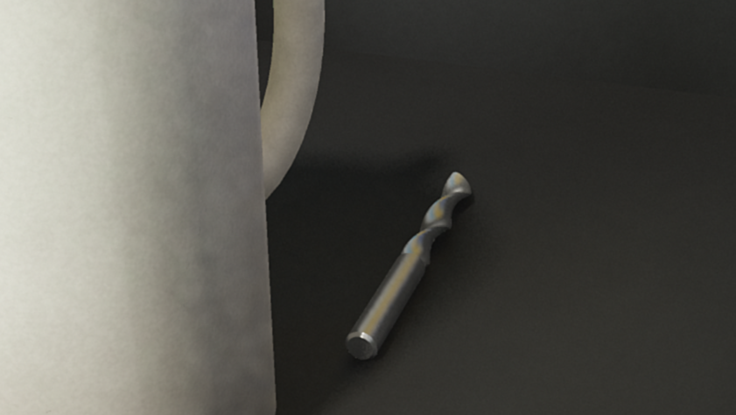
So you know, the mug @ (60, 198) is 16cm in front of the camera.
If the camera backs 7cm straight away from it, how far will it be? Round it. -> 23cm.
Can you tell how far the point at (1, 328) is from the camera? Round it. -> 17cm.
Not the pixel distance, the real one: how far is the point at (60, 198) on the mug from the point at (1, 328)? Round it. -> 2cm.
